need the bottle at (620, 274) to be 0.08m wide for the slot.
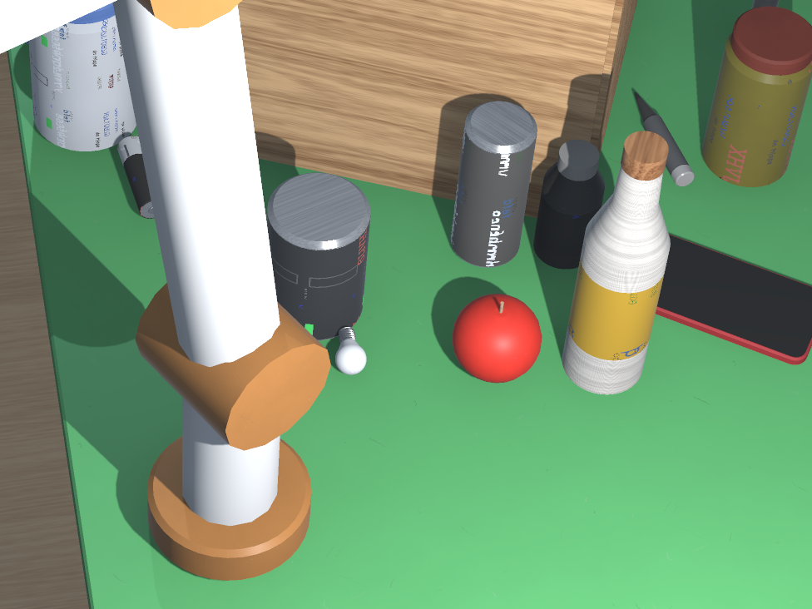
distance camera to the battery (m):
1.89
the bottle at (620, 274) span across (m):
0.06
